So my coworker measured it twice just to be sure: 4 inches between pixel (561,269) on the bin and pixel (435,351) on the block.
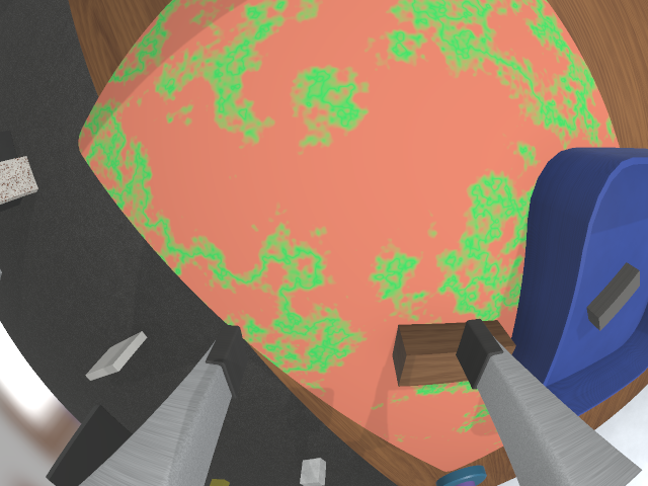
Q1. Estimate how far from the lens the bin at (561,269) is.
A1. 5.1 inches

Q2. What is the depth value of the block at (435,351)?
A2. 6.6 inches

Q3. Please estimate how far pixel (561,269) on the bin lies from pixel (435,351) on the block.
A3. 4 inches

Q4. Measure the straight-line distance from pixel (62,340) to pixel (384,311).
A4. 104.8 inches

